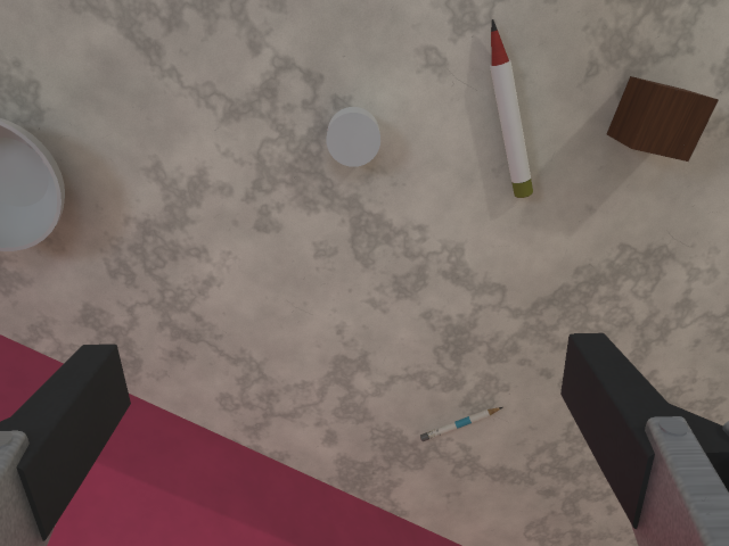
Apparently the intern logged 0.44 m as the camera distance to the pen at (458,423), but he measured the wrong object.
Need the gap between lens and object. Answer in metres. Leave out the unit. 0.555
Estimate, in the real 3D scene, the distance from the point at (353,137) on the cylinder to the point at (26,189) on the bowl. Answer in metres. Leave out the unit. 0.262
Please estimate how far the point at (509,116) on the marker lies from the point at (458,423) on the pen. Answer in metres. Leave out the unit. 0.301
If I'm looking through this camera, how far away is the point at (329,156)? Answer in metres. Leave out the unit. 0.437
